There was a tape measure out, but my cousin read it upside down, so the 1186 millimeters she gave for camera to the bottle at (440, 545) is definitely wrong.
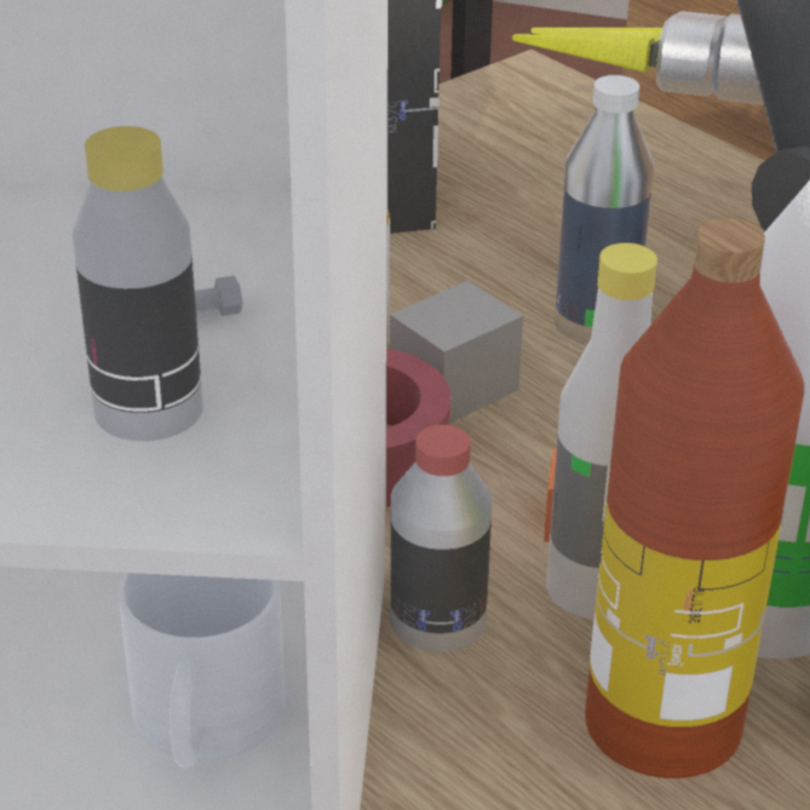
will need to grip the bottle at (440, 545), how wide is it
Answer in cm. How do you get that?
Distance ≈ 100.6 cm
Edge pixels: (391, 537), (489, 539)
Size in the image = √((489 - 391)² + (539 - 537)²) = 98 px
Focal length ≈ 1800 px
Real size = distance · size in the image / focal length = 100.6 · 98 / 1800 = 5.5 cm
